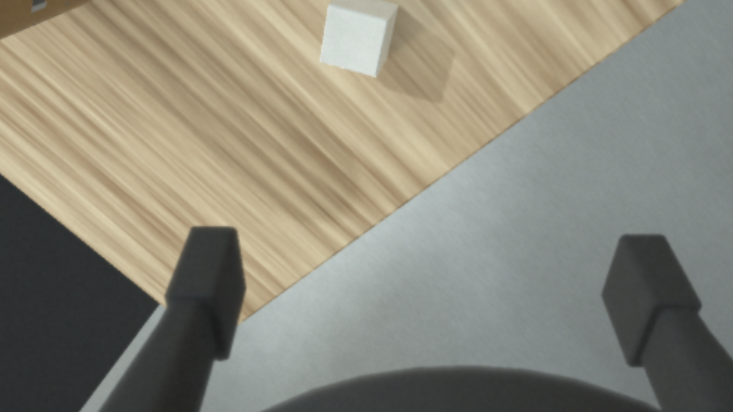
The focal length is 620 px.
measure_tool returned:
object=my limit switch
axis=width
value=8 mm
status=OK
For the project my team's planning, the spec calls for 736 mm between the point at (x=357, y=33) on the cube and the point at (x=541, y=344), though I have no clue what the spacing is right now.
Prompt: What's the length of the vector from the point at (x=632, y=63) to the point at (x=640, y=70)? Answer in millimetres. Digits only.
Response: 19

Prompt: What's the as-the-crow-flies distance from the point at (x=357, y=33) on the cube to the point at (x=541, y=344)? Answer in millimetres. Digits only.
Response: 1251

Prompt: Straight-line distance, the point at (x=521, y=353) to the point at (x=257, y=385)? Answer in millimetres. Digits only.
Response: 704

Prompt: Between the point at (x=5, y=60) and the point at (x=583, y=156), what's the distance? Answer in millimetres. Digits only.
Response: 991

